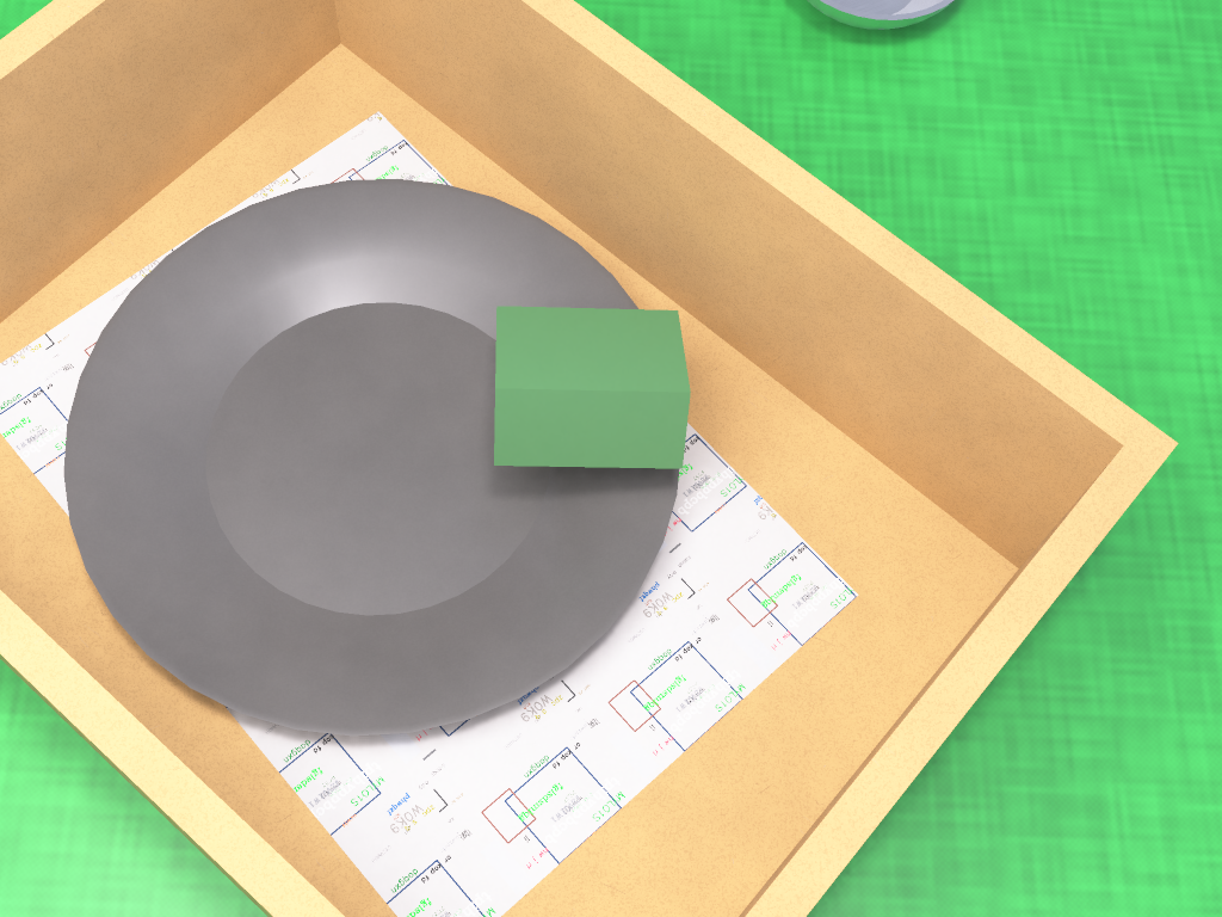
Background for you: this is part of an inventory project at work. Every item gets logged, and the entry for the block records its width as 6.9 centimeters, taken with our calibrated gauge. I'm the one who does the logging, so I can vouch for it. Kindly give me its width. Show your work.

True size = 6.9 cm, as given
No estimate is needed, so the answer is 6.9 cm.
